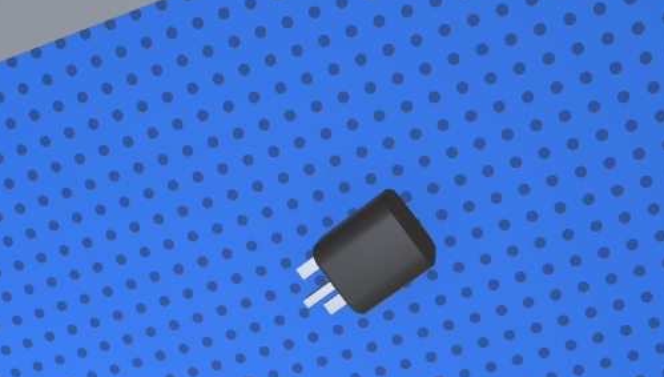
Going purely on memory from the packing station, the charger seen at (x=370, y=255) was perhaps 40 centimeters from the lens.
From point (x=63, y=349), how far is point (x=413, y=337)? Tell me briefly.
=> About 18.9 centimeters apart.
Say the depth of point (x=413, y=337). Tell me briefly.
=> Roughly 33.2 centimeters from the viewpoint.
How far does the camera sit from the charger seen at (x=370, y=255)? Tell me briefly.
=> Approximately 28.9 centimeters.
